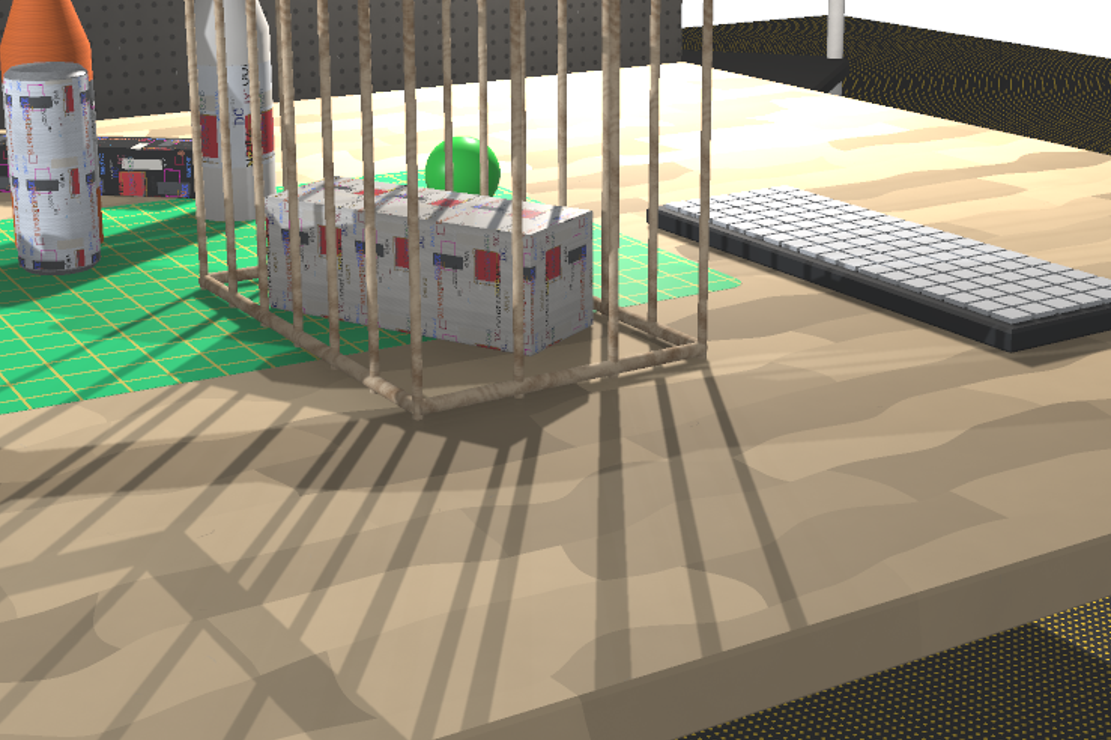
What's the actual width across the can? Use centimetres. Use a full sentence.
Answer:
The width of the can is 5.2 centimeters.
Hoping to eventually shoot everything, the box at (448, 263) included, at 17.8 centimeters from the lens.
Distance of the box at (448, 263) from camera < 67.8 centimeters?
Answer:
No.
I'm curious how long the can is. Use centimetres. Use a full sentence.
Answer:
Along its longest axis, the can measures 13.9 centimeters.
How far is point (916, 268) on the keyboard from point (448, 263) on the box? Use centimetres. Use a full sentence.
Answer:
Between point (916, 268) on the keyboard and point (448, 263) on the box, the distance is 30.2 centimeters.
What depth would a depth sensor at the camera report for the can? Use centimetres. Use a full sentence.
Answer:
The distance between the lens and the can is 114.6 centimeters.
